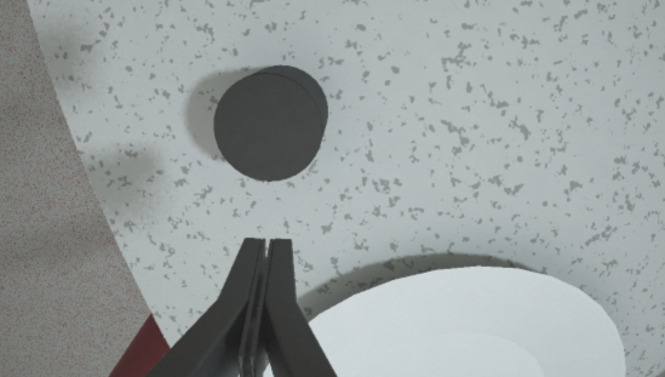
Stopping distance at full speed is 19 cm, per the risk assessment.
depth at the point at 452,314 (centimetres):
24.2
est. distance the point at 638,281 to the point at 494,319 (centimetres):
9.9
